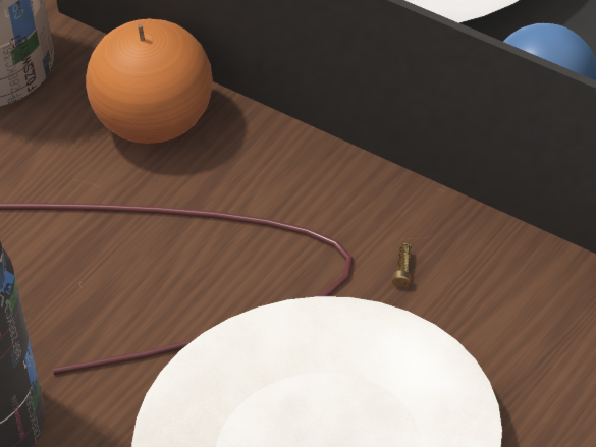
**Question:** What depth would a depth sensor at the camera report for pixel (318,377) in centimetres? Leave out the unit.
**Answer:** 154

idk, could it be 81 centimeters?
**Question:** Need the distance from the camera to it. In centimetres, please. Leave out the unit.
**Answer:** 154

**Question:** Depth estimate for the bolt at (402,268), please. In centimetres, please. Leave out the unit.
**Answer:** 158

